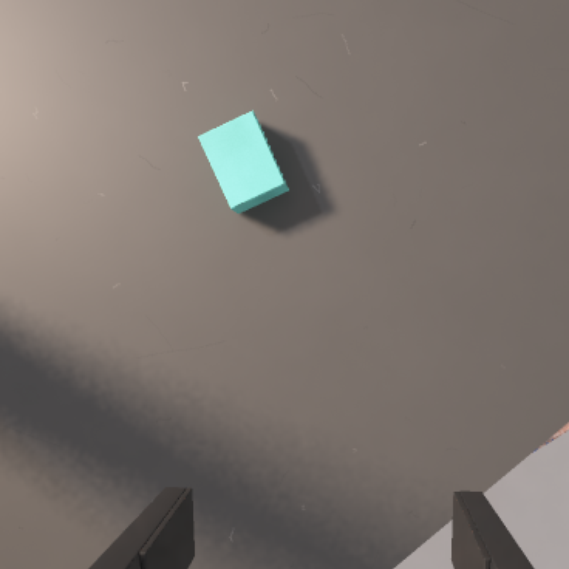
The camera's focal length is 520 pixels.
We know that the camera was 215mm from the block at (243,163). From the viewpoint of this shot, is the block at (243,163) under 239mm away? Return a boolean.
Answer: True
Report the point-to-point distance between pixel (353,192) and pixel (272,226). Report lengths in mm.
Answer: 37mm.
